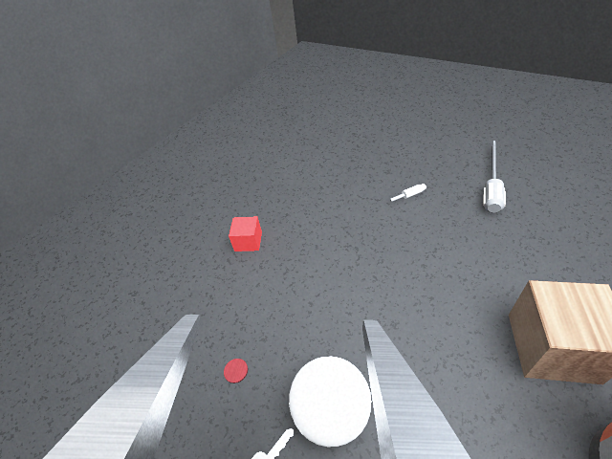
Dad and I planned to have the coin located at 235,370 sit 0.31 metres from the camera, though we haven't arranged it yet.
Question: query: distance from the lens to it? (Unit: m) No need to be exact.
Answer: 0.3

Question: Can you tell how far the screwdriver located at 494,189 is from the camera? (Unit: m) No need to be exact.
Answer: 0.39

